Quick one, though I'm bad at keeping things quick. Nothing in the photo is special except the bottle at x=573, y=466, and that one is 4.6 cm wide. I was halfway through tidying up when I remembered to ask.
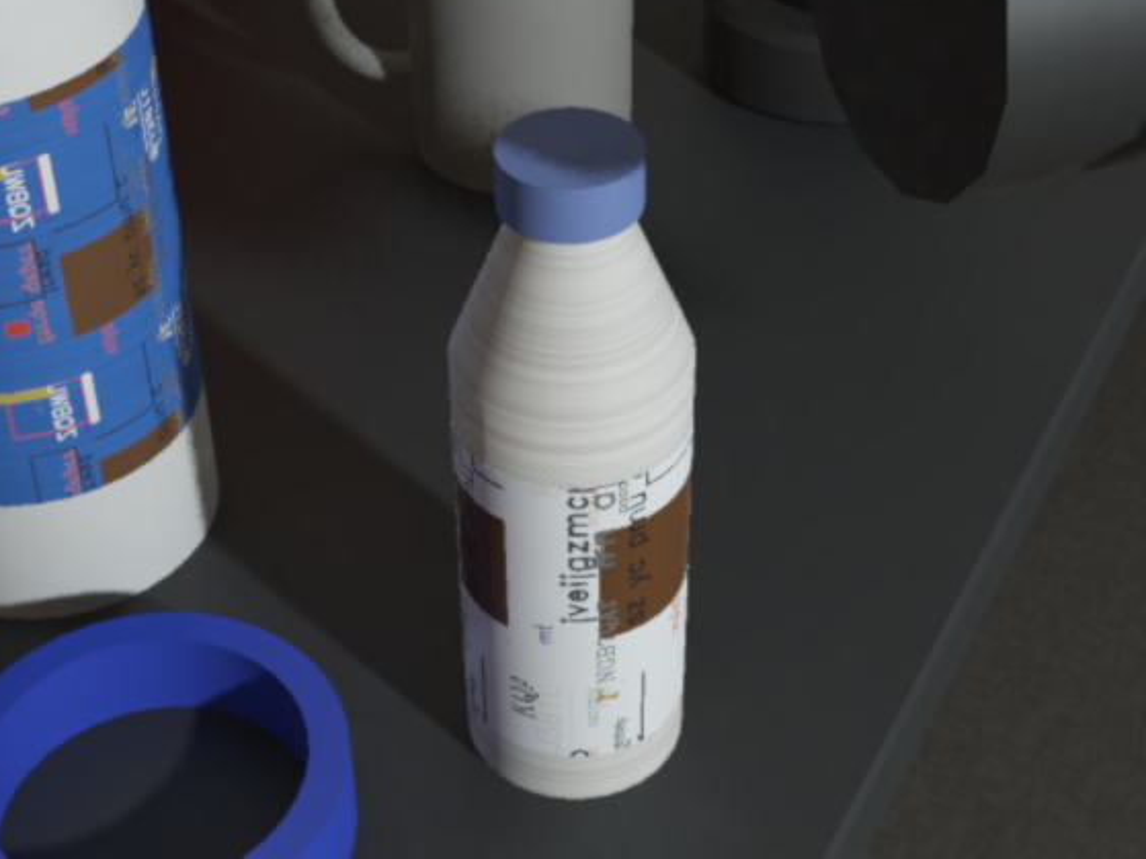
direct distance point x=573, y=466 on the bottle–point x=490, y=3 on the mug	23.5 cm.
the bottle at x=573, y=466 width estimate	4.6 cm.
